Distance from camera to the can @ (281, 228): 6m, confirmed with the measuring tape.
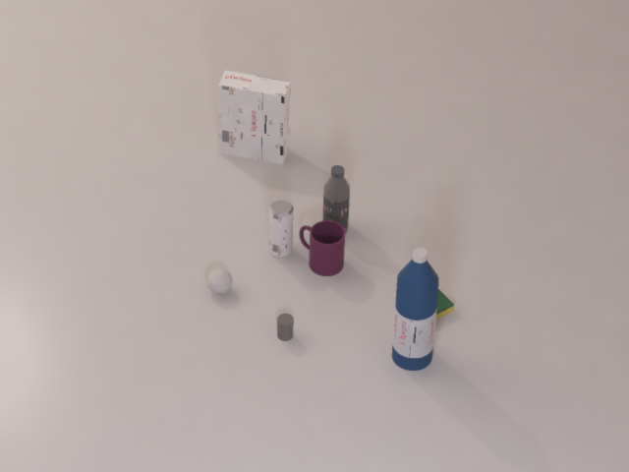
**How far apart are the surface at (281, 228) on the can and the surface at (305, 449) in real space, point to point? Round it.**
Straight-line distance, the surface at (281, 228) on the can to the surface at (305, 449): 0.6m.

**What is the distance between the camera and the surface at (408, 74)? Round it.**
The surface at (408, 74) is at a depth of 6.6m.

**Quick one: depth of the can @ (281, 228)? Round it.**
The camera is separated from the can @ (281, 228) by 6m.

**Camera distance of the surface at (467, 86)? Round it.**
The depth of the surface at (467, 86) is 6.6m.

